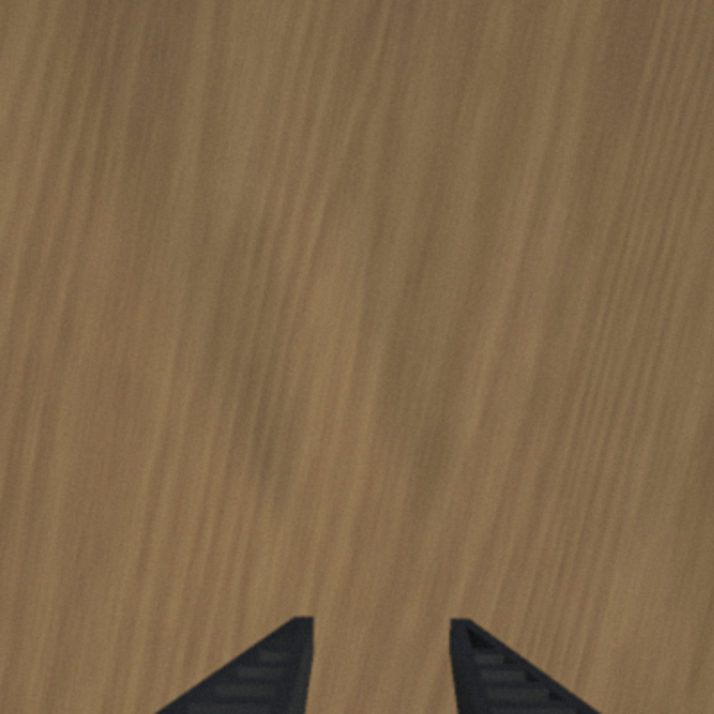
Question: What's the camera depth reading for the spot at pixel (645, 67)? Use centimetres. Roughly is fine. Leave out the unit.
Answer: 15

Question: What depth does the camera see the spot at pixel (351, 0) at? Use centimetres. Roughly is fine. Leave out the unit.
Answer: 15

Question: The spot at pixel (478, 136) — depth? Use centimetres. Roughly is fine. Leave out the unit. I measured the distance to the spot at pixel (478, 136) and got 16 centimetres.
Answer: 16

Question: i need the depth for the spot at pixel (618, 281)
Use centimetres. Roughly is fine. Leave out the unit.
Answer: 16

